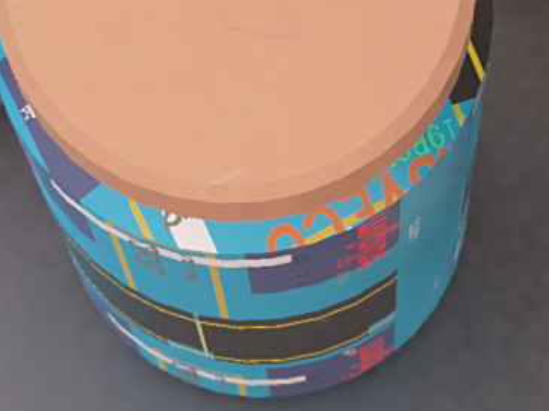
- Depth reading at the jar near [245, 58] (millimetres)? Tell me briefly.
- Maybe 392 mm.
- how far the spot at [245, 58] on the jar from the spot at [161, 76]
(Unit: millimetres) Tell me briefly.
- Roughly 11 mm in a straight line.
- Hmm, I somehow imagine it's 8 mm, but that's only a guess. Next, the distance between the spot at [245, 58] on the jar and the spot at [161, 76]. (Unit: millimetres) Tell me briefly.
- 11 mm or so.
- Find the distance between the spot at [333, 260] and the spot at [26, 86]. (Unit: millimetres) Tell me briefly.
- Estimated: 55 mm.
